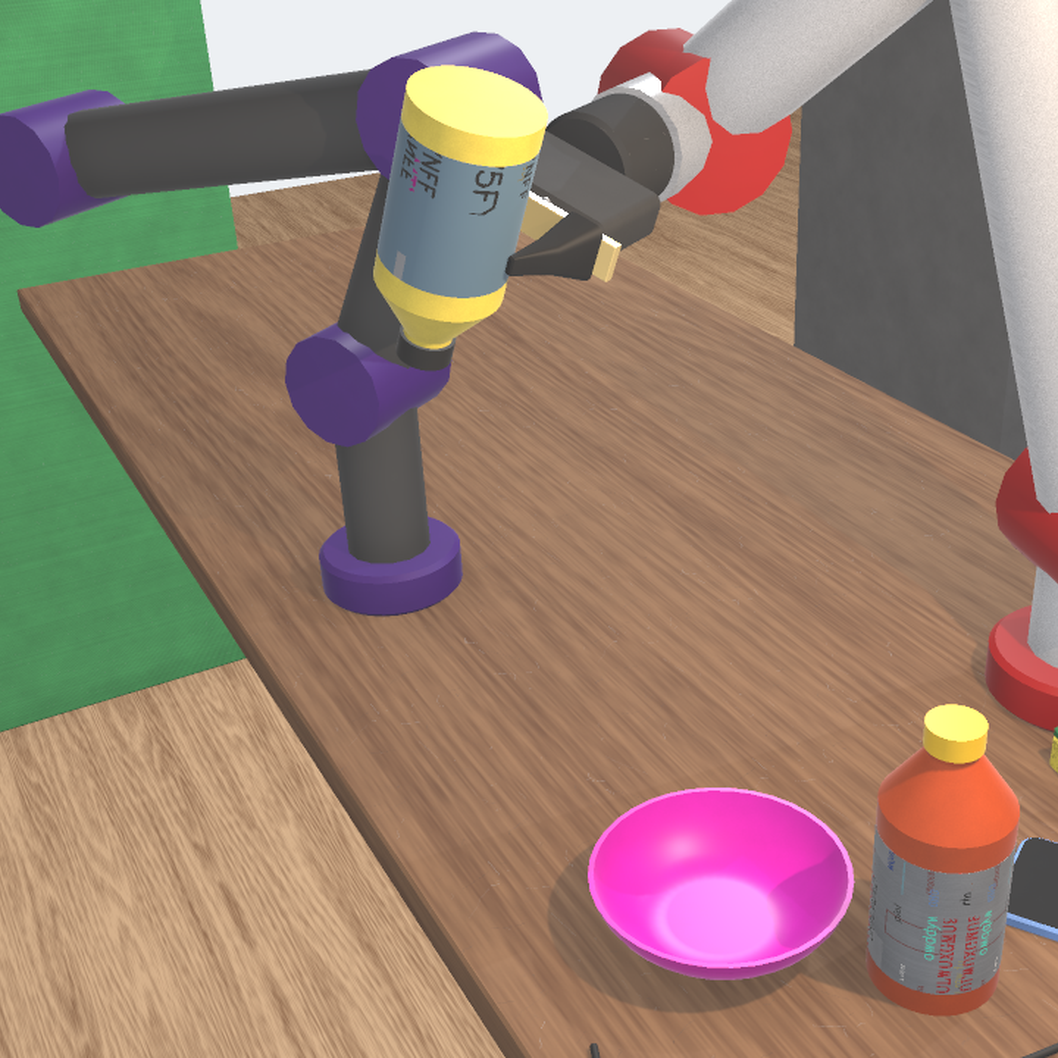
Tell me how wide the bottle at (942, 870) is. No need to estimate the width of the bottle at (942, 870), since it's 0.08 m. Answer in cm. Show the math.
Physical span ~ 8.0 cm, as given
So the width is 8.0 cm.
